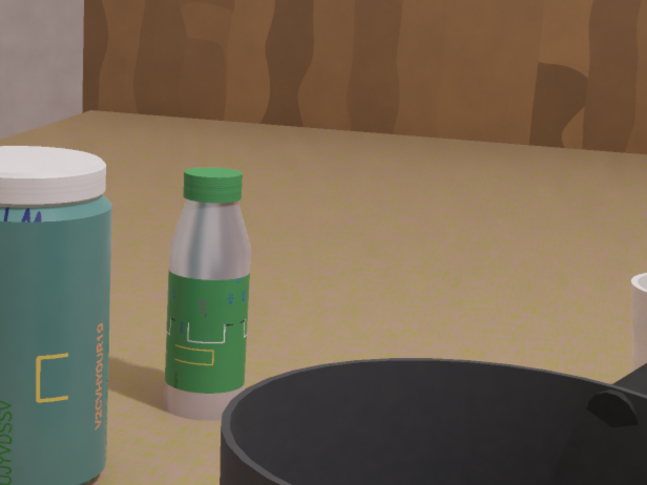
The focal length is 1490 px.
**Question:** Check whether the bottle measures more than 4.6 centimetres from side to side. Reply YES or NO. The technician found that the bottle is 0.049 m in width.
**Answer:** YES.

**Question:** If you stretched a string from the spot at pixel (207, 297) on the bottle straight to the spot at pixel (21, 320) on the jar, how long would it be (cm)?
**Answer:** 17.6 centimetres.

